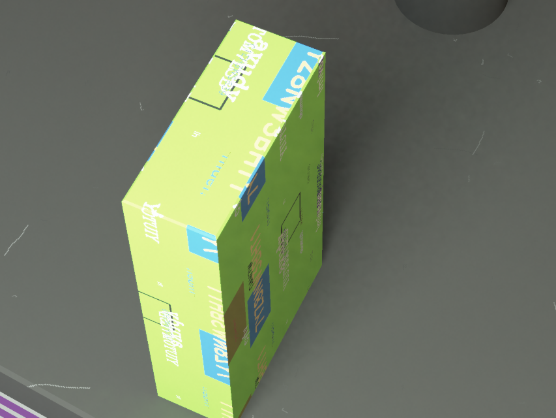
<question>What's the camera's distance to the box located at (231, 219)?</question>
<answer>around 21.2 inches</answer>
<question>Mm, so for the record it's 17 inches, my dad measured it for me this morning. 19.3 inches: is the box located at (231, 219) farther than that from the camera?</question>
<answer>no</answer>
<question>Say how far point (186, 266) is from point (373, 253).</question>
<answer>around 5.4 inches</answer>
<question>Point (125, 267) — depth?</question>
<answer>around 22.4 inches</answer>
